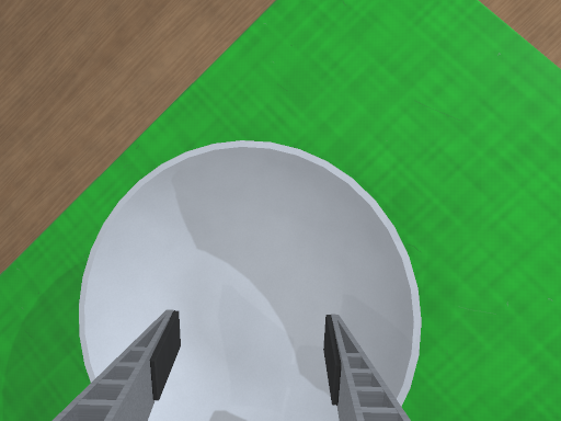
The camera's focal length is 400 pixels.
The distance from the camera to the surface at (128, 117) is 1.12 m.
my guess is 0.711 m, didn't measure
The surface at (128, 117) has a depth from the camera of 1.12 m.
